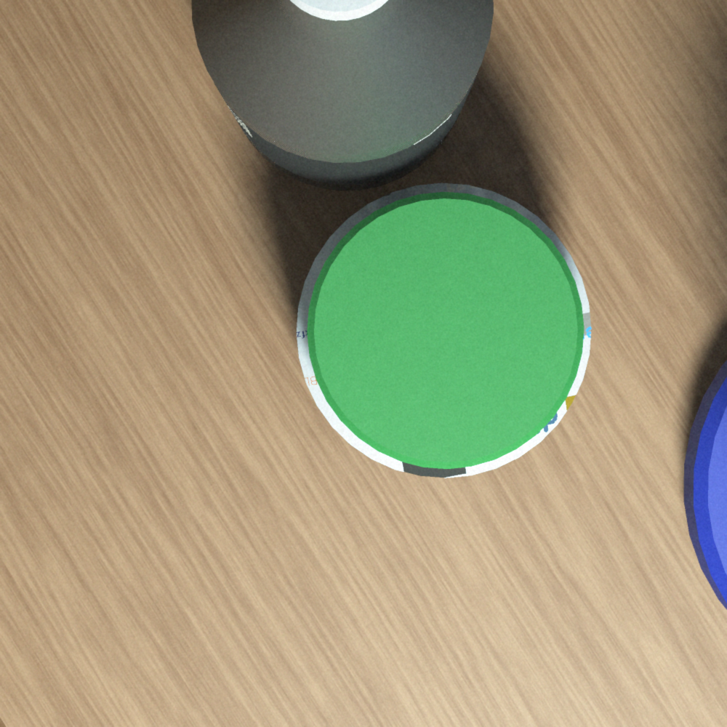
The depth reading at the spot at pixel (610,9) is 91 cm.
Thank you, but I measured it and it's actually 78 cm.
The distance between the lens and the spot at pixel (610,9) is 78 cm.
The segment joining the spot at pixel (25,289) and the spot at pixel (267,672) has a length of 12 cm.
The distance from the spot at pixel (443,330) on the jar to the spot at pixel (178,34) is 13 cm.
